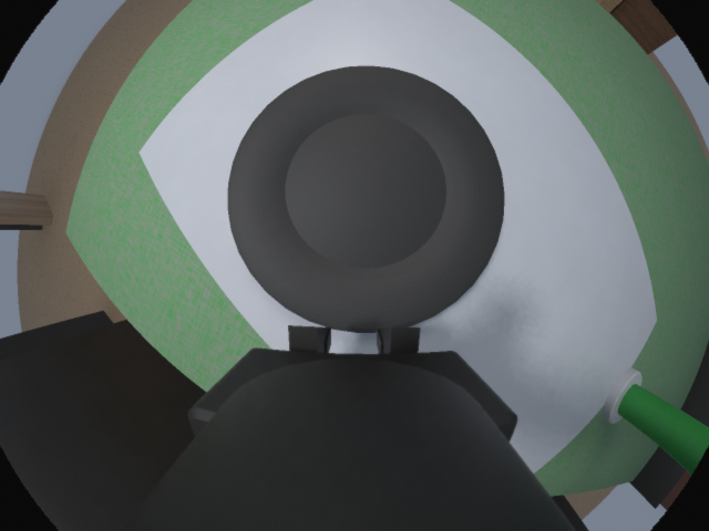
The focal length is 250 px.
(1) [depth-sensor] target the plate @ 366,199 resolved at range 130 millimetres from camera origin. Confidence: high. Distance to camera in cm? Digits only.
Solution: 13
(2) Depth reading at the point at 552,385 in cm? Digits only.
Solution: 13.4
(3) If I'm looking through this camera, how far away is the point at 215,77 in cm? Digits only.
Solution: 13.1
